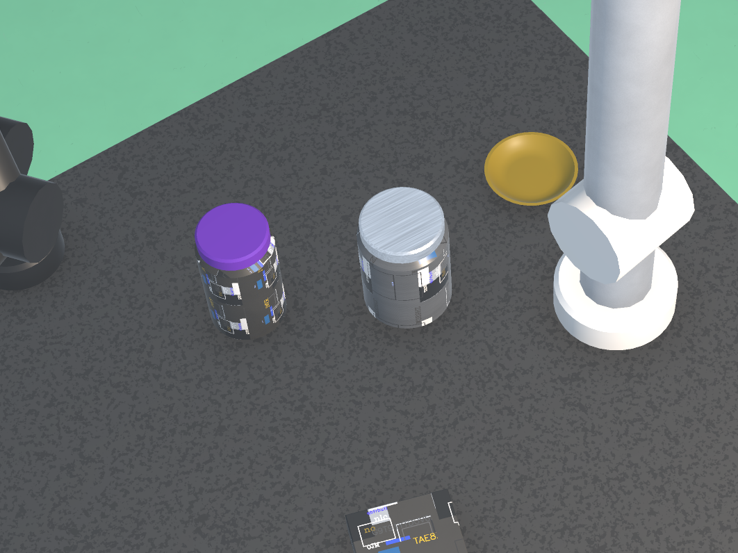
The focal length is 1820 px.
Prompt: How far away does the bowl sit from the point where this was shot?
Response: ~1.66 metres

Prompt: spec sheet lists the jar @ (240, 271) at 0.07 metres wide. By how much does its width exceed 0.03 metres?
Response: 0.04 metres

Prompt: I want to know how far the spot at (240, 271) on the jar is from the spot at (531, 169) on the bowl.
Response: ~0.34 metres

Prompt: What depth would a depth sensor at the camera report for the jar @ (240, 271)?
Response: ~1.6 metres

